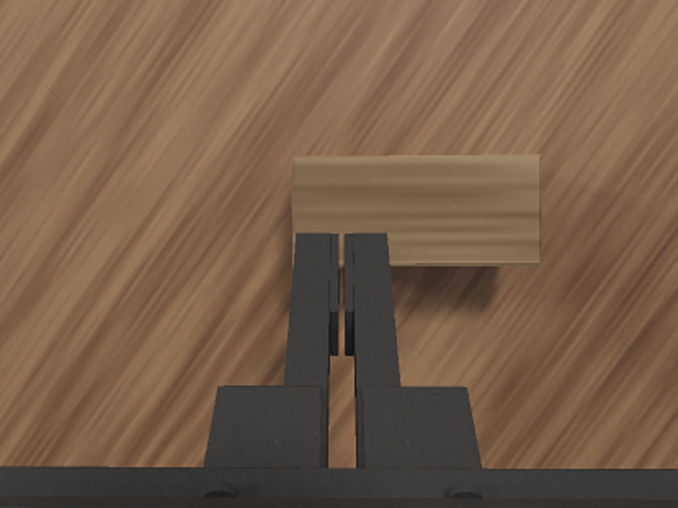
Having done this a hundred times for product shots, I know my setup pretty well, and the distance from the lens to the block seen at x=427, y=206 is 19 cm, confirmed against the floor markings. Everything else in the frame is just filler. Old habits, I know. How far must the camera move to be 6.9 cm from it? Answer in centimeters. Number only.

12.1

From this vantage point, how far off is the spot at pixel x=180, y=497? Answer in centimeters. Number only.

9.6

